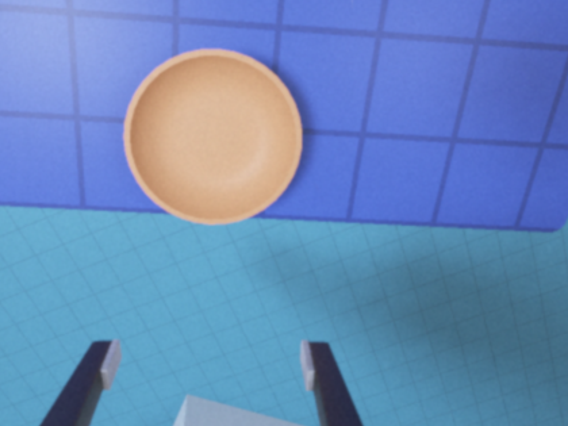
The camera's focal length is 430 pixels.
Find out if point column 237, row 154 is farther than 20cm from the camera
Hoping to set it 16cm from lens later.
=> Yes.
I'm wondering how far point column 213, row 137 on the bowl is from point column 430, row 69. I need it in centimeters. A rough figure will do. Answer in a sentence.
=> I'd say 13cm.
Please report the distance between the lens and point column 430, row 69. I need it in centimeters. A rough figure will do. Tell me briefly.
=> About 25cm from the camera.
